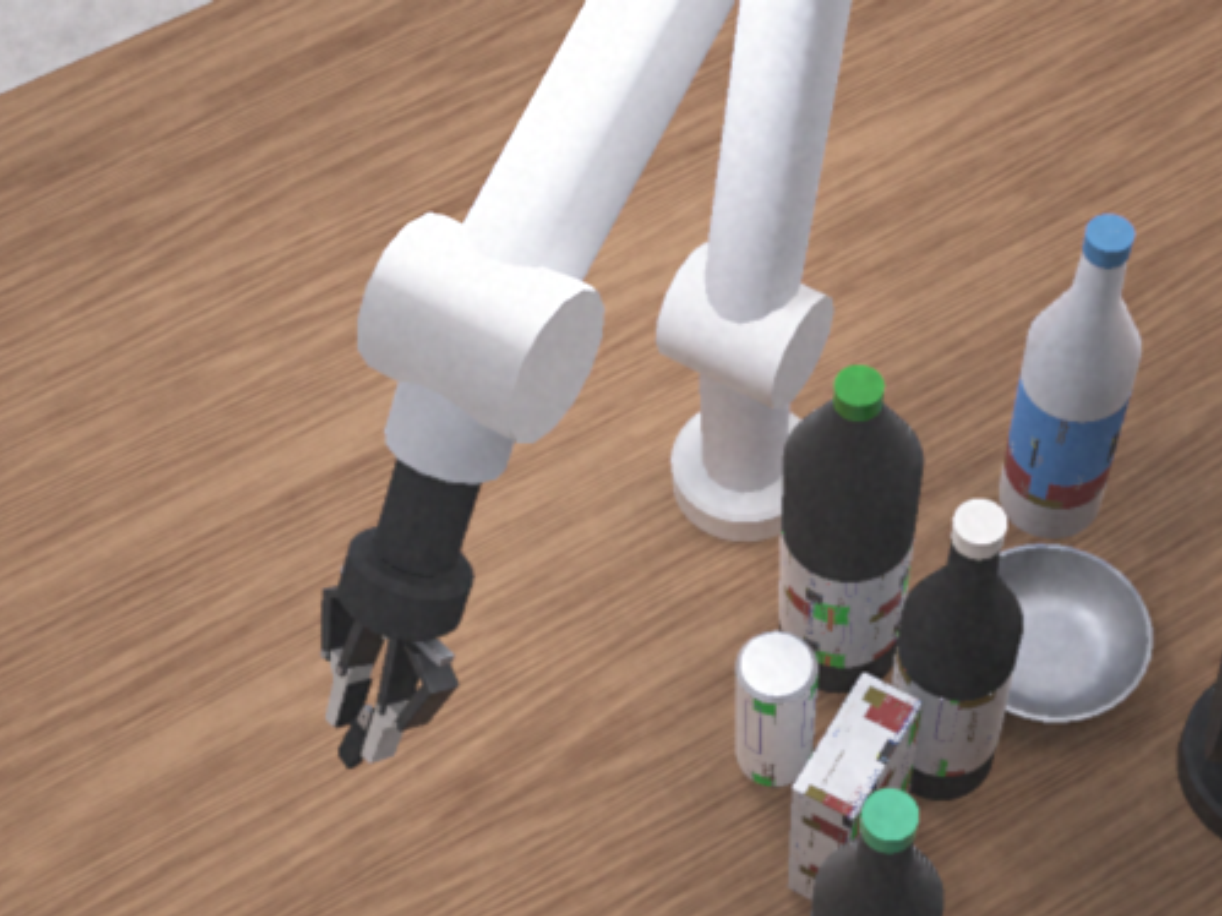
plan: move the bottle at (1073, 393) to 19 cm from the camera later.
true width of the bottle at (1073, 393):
7 cm.
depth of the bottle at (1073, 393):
139 cm.
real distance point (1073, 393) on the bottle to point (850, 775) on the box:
31 cm.
